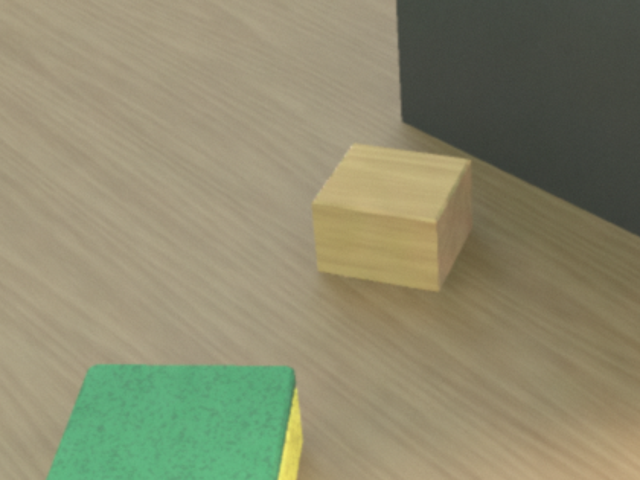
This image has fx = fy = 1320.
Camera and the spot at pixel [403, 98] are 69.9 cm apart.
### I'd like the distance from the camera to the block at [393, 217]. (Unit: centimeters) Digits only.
56.7

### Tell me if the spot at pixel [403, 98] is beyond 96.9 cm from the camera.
nope

